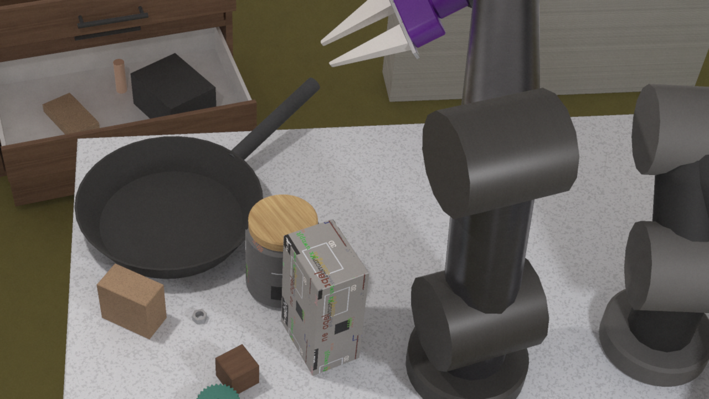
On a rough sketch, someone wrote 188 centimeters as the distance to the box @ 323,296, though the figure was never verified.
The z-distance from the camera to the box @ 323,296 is 118 centimeters.
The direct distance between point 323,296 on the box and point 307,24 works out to 208 centimeters.
